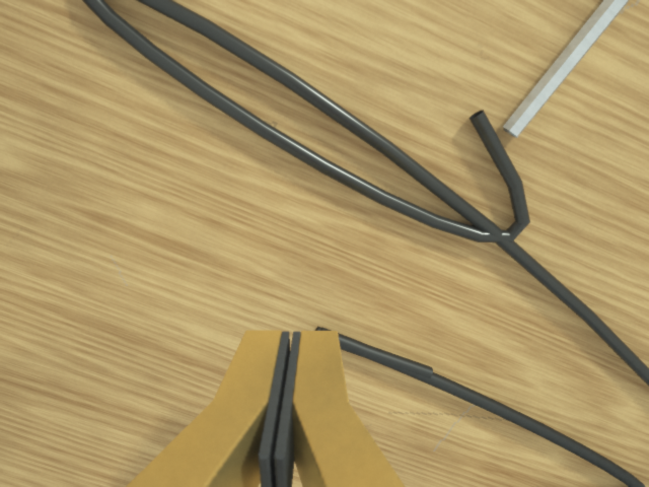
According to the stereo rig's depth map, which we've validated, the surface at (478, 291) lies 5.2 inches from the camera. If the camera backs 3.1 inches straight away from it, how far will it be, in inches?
8.3 inches
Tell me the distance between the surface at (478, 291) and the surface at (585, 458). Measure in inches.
about 2.8 inches
